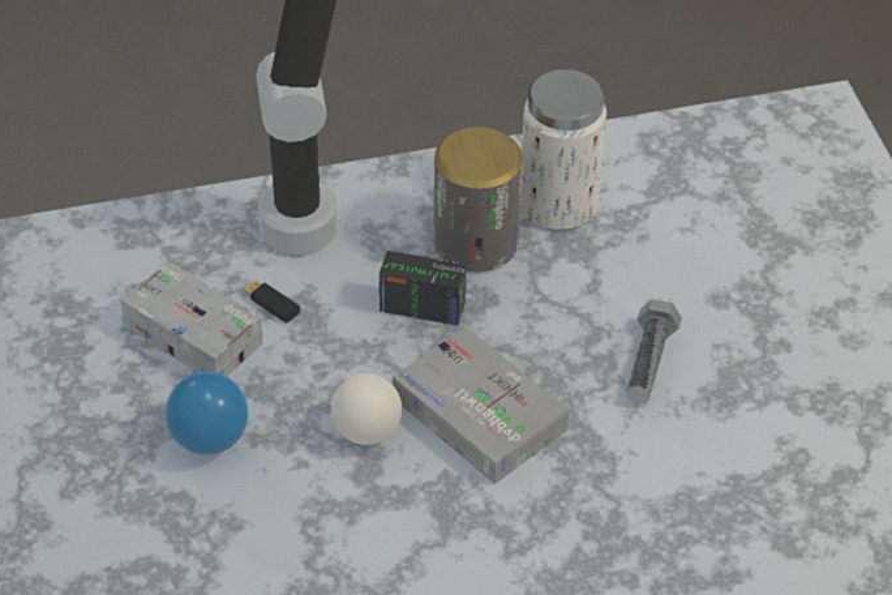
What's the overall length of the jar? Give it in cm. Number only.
14
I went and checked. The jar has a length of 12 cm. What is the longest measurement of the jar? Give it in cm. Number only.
12
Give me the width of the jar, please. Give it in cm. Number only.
6
